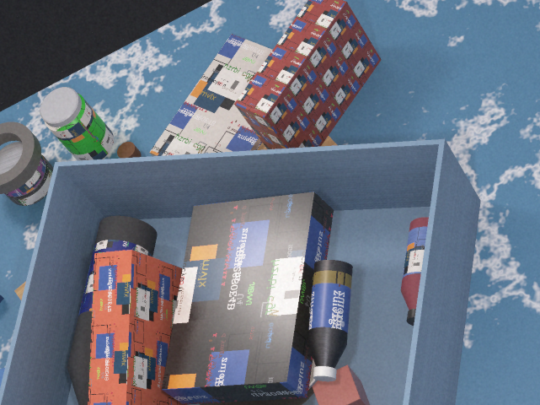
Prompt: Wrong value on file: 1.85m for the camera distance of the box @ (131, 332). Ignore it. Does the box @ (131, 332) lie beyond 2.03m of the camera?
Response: Yes.

